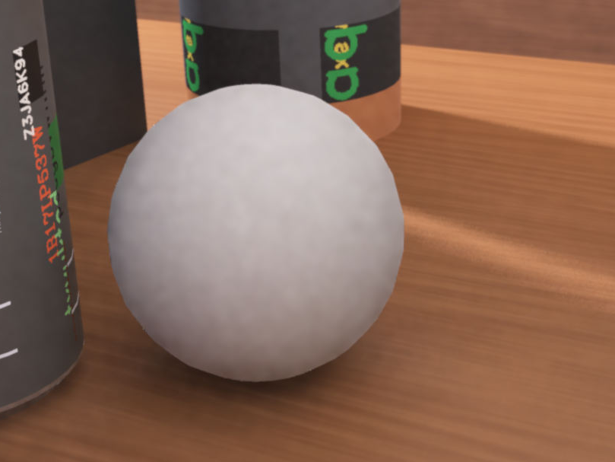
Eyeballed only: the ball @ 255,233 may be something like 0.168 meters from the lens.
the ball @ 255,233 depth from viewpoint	0.204 meters
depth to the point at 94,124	0.365 meters
